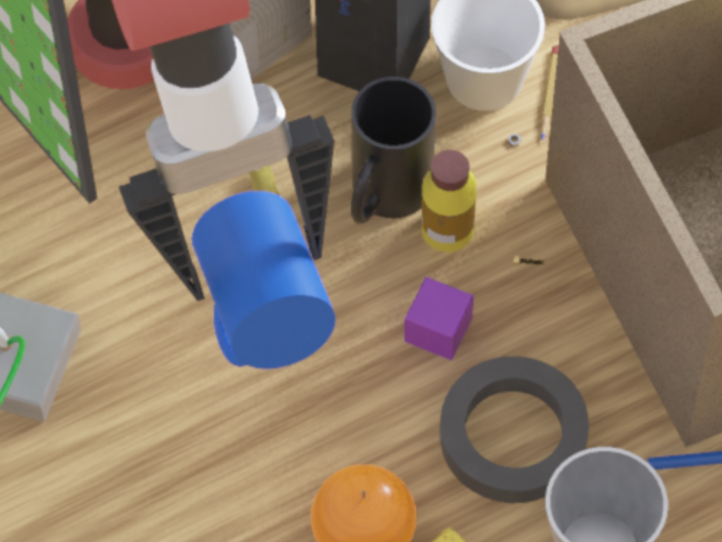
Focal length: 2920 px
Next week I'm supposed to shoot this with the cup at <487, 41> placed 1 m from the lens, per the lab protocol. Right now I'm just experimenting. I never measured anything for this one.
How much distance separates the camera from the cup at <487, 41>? 2.4 m.
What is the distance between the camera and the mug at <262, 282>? 2 m.
